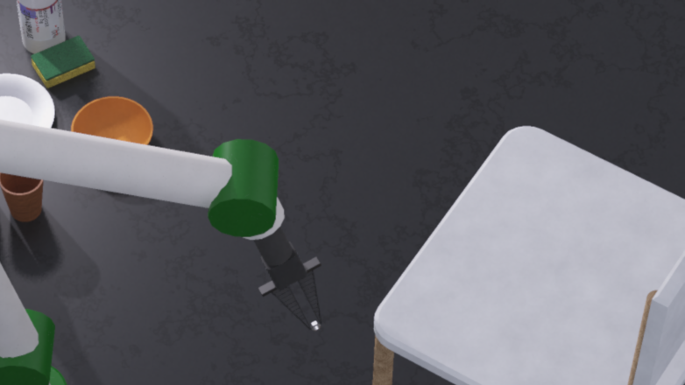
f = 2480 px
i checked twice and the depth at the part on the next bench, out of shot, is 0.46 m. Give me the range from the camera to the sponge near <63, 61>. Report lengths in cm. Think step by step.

Real span ≈ 9.9 cm
Opposite edges: (37, 72), (89, 50)
Apparent span = sqrt((89 - 37)^2 + (72 - 50)^2) = 56 px
Distance = focal length * real span / apparent span = 2480 * 9.9 / 56 = 438.4 cm
